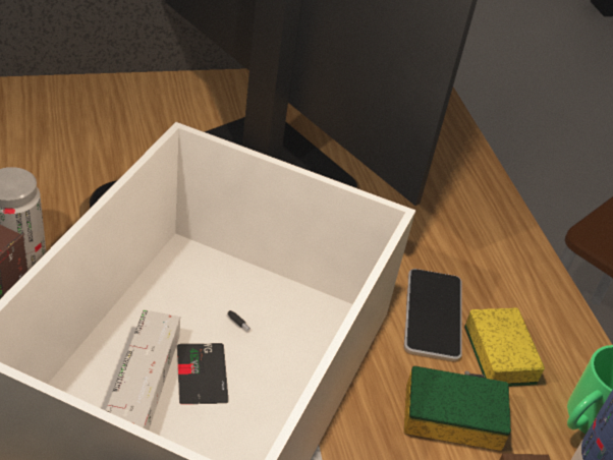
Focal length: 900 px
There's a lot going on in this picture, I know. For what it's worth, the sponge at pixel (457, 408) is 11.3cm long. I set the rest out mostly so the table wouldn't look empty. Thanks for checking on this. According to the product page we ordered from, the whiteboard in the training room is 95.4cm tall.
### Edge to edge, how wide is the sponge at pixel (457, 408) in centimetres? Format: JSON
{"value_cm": 7.7}

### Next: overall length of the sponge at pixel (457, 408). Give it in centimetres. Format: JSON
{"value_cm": 11.3}

